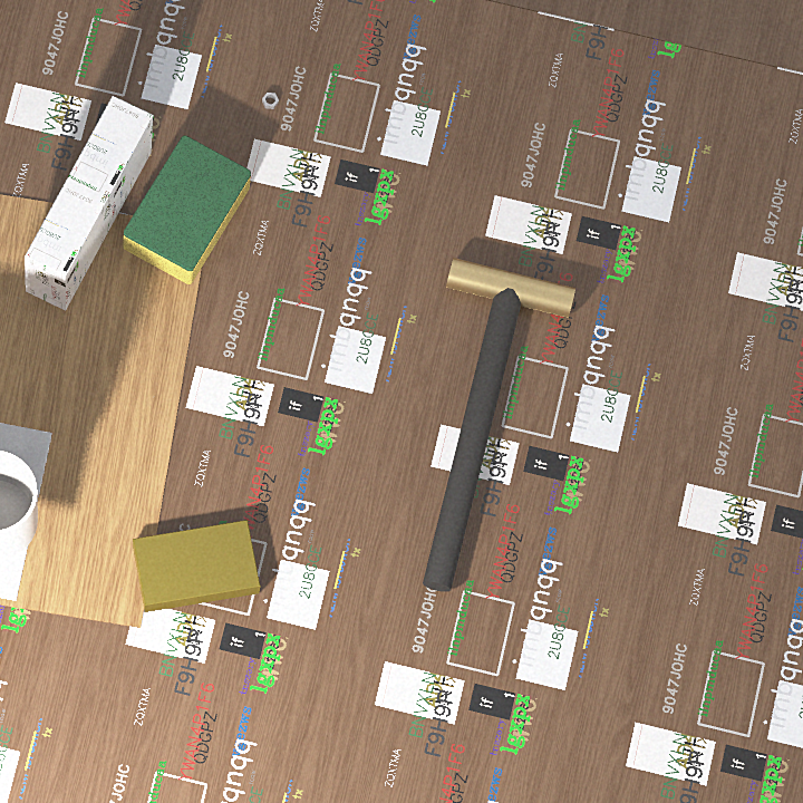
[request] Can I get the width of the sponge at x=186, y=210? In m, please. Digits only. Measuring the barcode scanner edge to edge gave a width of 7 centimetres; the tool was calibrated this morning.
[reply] 0.07
